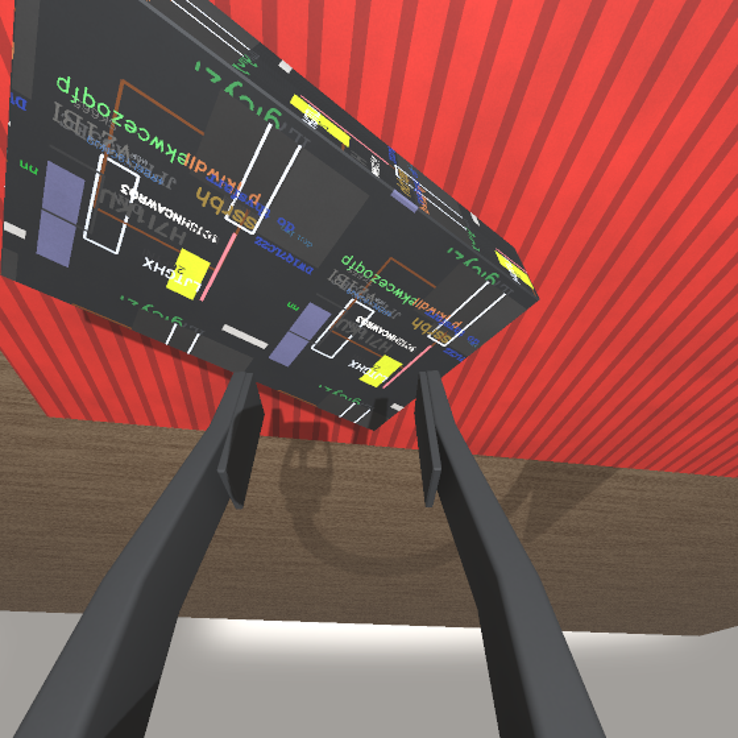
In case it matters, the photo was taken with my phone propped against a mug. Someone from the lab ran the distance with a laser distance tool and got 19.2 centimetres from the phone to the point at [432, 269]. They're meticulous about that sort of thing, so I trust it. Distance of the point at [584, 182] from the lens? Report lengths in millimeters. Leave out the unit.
215
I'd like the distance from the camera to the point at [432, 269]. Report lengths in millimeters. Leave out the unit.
192
